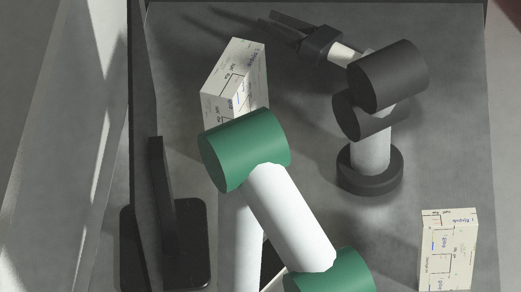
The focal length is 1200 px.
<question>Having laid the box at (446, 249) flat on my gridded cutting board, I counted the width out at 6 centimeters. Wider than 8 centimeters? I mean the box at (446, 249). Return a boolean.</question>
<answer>false</answer>
